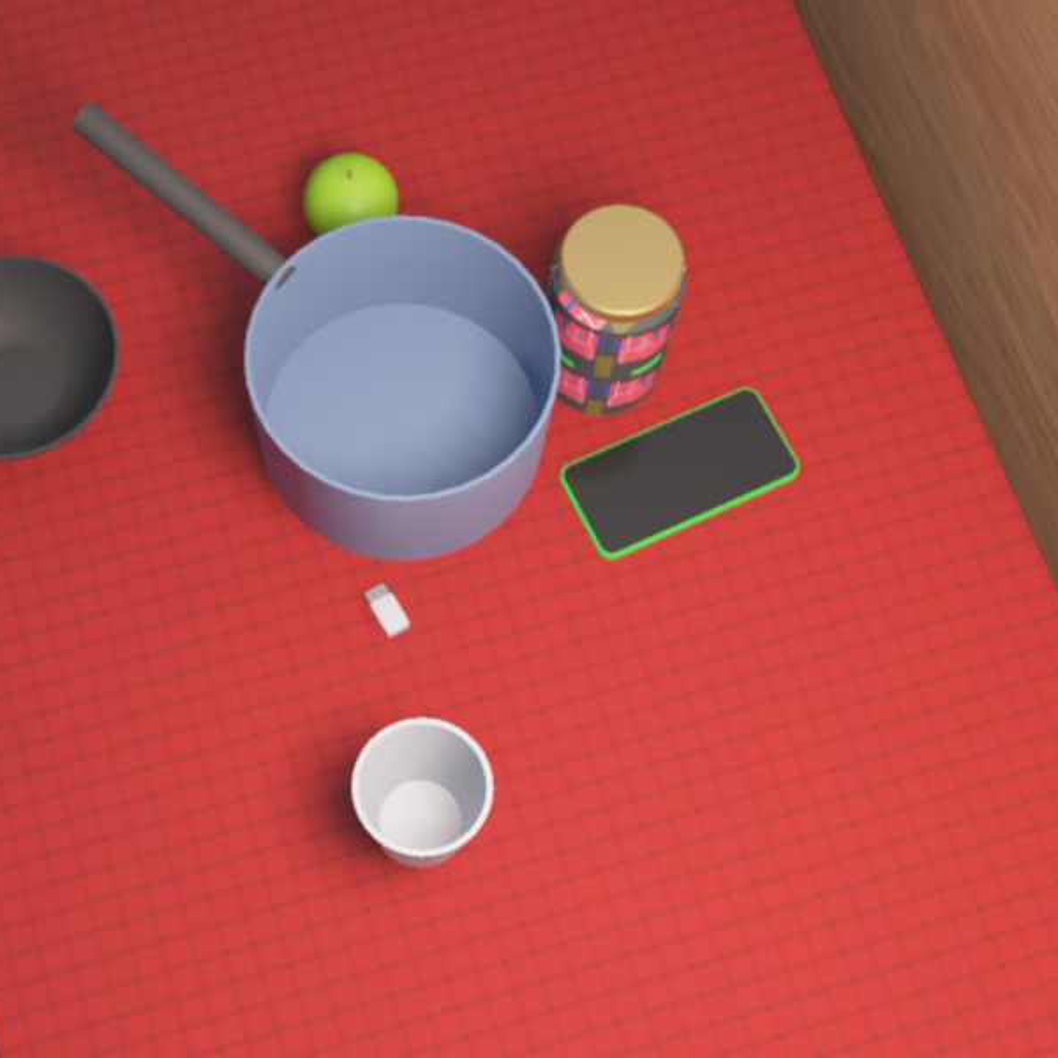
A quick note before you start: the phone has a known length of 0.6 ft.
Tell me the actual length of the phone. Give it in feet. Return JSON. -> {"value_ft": 0.6}
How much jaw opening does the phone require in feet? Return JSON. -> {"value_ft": 0.3}
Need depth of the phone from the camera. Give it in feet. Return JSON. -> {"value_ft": 5.3}
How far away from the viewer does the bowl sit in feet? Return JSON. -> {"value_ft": 5.4}
